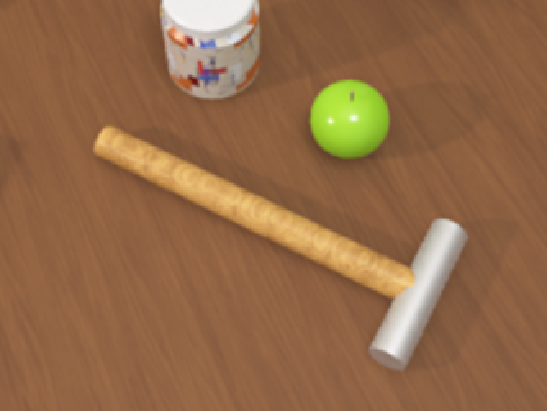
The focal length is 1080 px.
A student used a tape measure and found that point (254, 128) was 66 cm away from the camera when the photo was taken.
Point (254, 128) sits 66 cm from the camera.
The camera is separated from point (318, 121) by 63 cm.
